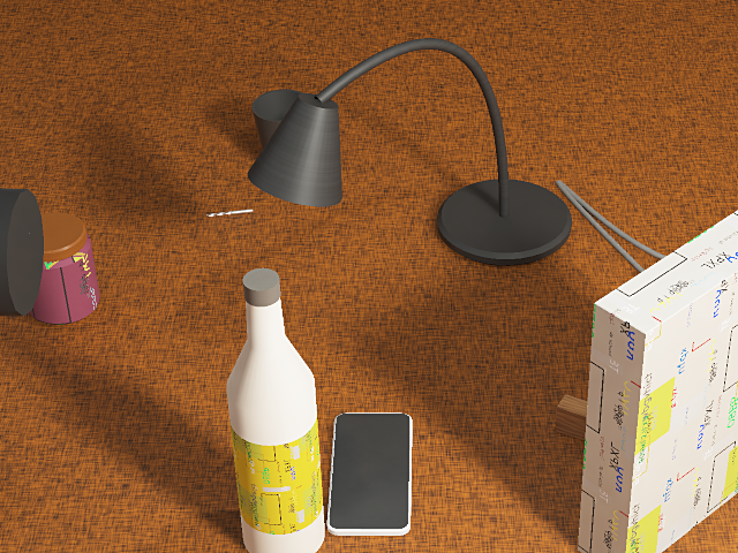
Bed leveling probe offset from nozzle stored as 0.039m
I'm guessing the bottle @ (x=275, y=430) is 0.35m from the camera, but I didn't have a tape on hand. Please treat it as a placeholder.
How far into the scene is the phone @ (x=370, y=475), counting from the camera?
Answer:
1.6m
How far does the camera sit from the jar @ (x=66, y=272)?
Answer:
1.76m
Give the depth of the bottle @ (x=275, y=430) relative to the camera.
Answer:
1.42m
